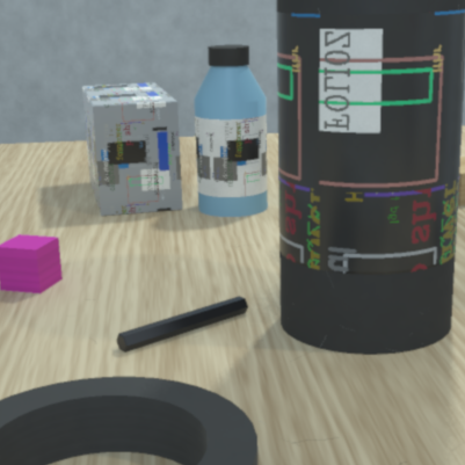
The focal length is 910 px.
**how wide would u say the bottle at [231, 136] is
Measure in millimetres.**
Approx. 52 mm

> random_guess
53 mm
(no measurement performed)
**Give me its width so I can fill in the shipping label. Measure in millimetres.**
Approx. 52 mm

